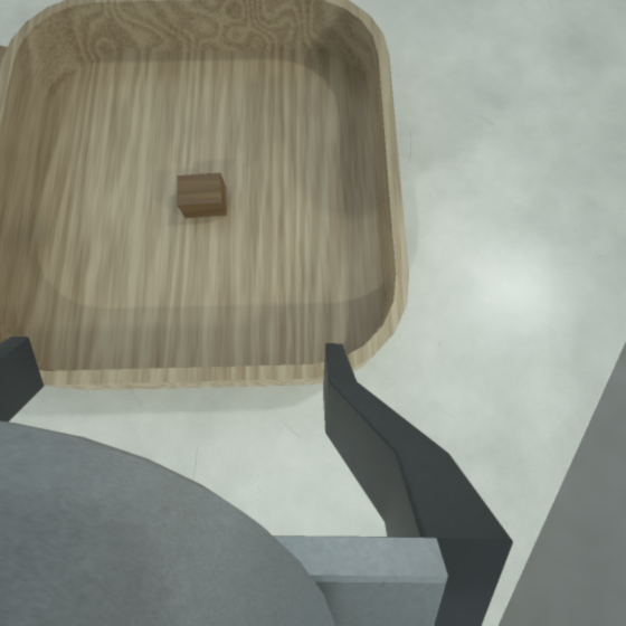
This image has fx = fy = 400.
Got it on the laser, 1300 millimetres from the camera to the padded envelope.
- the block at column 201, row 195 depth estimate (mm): 241
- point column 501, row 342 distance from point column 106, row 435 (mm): 235
